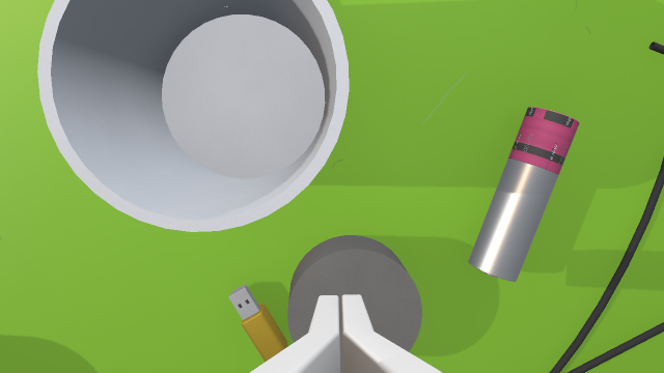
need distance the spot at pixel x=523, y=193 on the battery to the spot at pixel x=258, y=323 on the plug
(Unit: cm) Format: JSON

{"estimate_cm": 12}

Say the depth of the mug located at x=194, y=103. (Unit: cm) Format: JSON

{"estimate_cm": 22}

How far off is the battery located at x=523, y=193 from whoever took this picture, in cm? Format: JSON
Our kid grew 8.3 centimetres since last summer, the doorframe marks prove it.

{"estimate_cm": 21.4}

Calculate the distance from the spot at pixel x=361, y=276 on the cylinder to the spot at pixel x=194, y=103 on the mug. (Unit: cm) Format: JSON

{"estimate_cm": 9.8}

